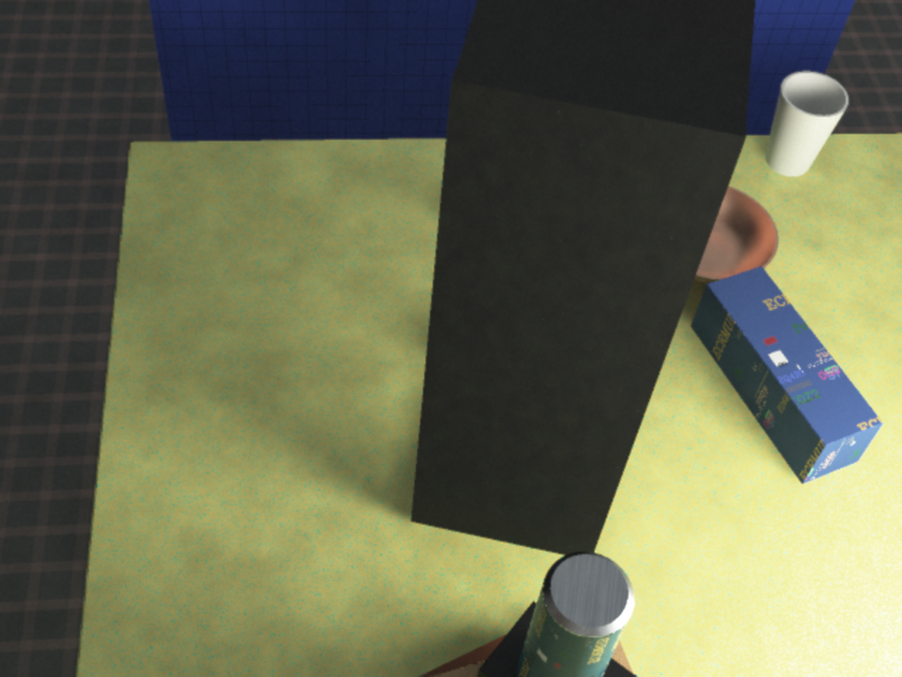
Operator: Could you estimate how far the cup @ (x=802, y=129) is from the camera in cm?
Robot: 131
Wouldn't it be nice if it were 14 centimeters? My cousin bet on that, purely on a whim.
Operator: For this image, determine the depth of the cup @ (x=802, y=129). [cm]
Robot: 131
